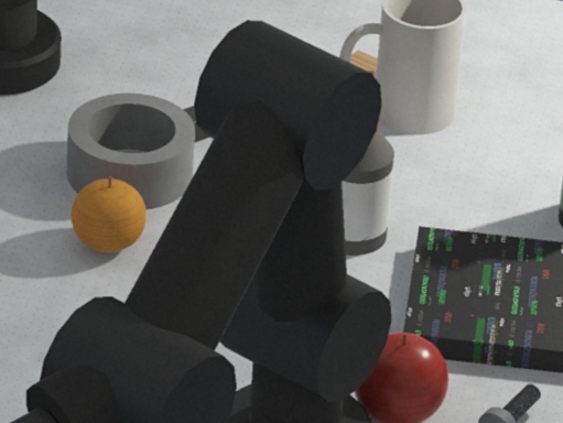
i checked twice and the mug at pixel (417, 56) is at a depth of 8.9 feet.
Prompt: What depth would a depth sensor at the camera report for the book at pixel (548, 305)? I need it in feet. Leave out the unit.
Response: 8.4

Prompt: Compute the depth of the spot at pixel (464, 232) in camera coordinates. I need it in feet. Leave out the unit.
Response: 8.6

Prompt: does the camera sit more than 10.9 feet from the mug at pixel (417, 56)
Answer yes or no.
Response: No.

